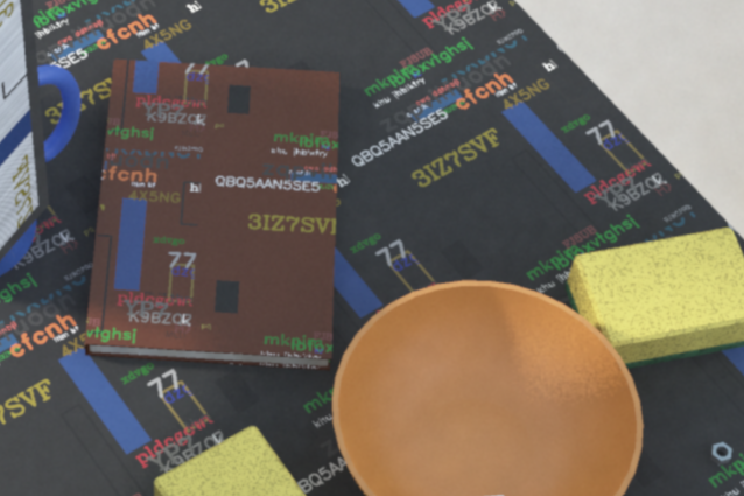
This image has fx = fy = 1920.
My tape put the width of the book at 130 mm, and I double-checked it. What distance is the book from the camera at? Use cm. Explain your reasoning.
Real size: about 13.0 cm (from the question)
Edges: (99, 206), (335, 221)
Size in the image = sqrt((335 - 99)^2 + (221 - 206)^2) = 236 px
Depth = focal length * real size / size in the image = 1920 * 13.0 / 236 = 105.8 cm
